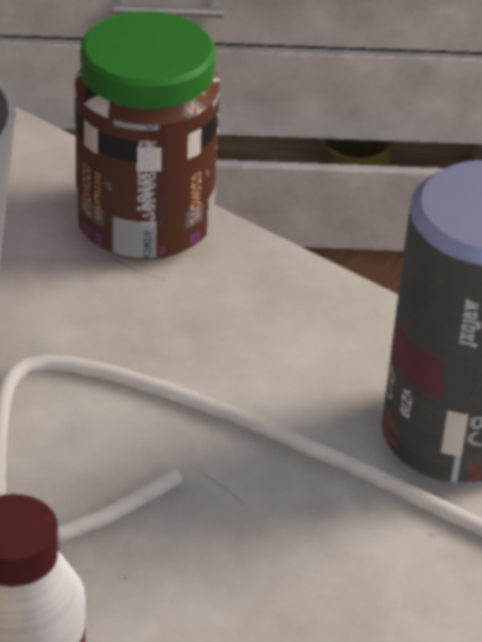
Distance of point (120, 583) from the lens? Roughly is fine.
79cm
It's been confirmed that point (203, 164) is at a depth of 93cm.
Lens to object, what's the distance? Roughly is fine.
93cm
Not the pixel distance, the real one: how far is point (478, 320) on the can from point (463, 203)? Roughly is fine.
5cm
